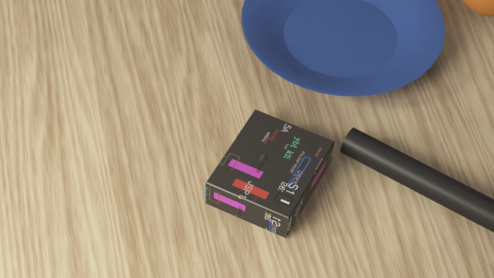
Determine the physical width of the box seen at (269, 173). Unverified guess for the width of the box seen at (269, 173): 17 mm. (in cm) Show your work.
Depth ≈ 86.3 cm
Endpoints: (225, 153), (313, 191)
Apparent size = √((313 − 225)² + (191 − 153)²) = 96 px
Focal length ≈ 1020 px
Real size = depth × apparent size ÷ focal length = 86.3 × 96 ÷ 1020 = 8.1 cm
